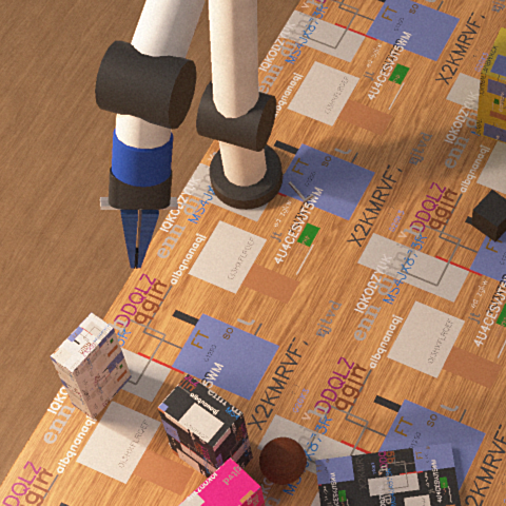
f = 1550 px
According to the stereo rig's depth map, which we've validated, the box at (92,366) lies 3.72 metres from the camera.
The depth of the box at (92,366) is 3.72 metres.
